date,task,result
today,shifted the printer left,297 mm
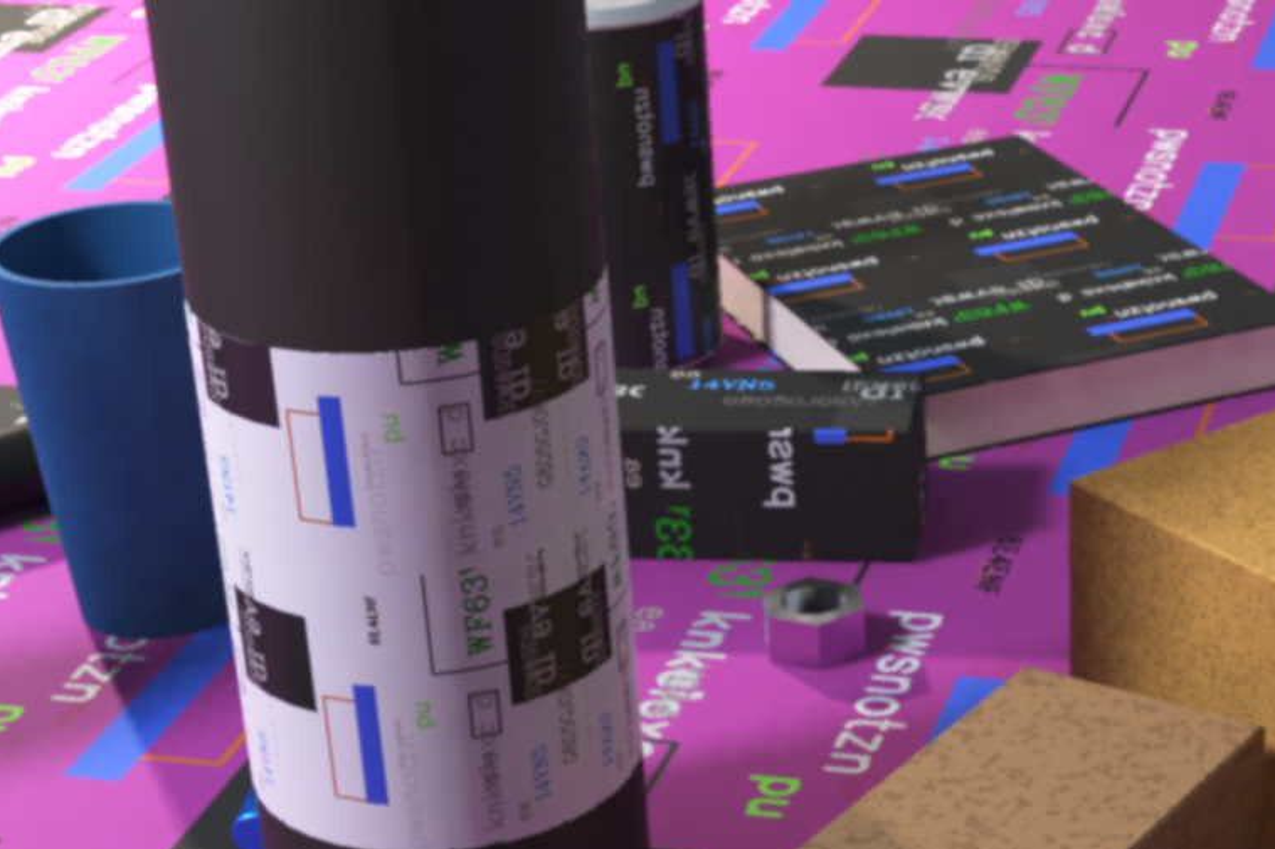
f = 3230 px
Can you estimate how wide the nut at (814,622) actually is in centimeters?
2.6
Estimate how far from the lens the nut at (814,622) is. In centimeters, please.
84.5
